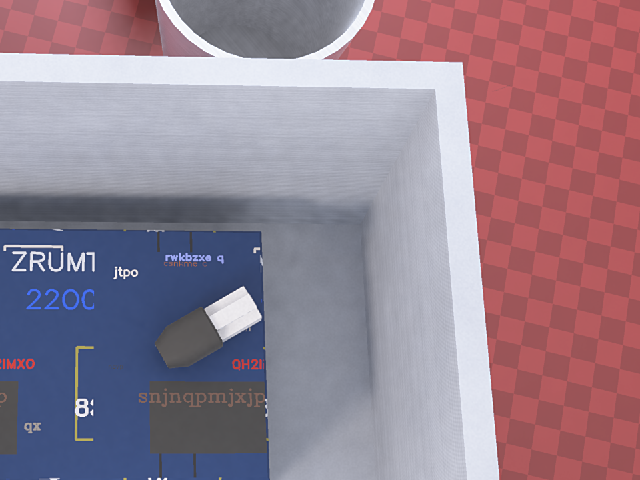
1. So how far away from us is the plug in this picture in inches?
roughly 18 inches
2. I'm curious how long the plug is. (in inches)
roughly 1.3 inches
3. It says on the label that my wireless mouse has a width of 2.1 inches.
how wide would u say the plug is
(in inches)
roughly 0.6 inches
